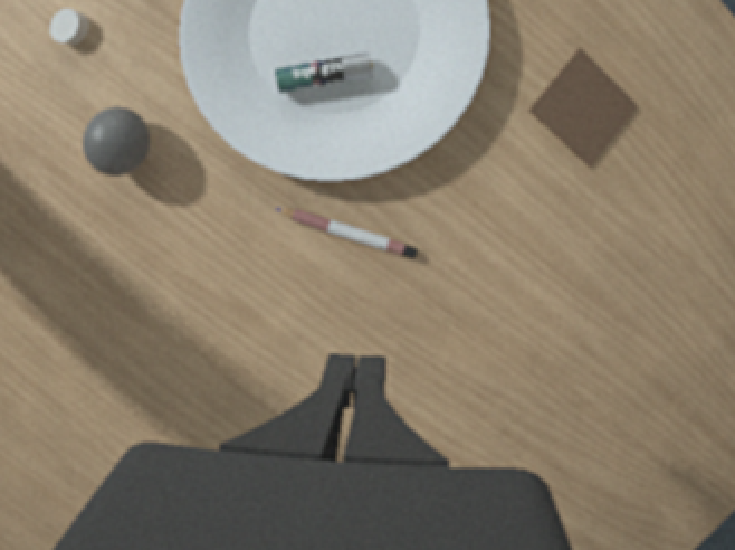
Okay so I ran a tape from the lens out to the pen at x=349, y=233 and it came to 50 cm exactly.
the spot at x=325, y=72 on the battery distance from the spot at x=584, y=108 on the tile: 25.4 cm
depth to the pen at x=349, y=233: 50 cm
